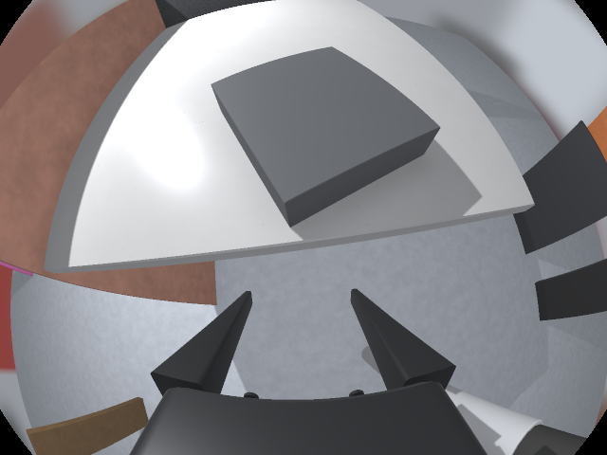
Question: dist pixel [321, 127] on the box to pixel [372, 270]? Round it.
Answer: The direct distance between pixel [321, 127] on the box and pixel [372, 270] works out to 1.05m.

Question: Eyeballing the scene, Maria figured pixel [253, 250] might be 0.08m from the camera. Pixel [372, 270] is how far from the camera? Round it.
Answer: Relative to the camera, pixel [372, 270] sits at a depth of 1.12m.

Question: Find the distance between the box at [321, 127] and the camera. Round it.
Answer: The depth of the box at [321, 127] is 0.19m.

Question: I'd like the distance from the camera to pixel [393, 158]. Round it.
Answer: The range from the camera to pixel [393, 158] is 0.2m.

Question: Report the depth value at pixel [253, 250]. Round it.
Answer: The distance from the camera to pixel [253, 250] is 0.21m.

